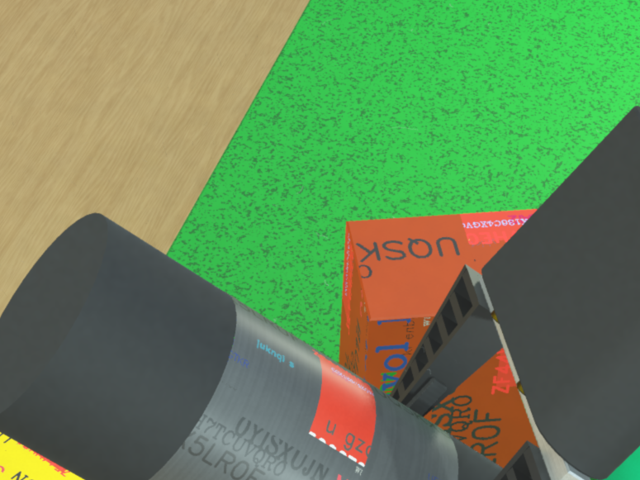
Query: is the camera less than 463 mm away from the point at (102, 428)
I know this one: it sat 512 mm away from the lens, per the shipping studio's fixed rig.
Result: No.
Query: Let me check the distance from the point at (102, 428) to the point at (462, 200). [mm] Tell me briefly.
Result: It comes to 788 mm.
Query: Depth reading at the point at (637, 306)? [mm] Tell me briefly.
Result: 508 mm.
